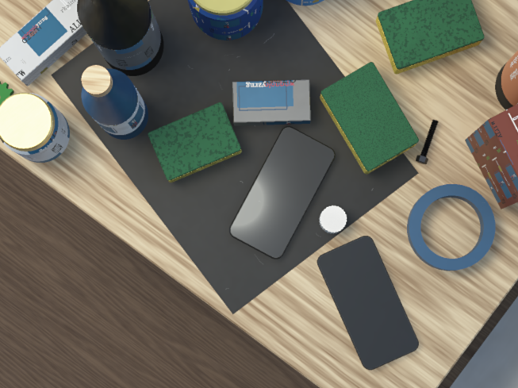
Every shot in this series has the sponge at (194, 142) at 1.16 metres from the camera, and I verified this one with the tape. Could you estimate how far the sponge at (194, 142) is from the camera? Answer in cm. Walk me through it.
Distance ≈ 116.0 cm (as stated)
Answer: 116.0 cm
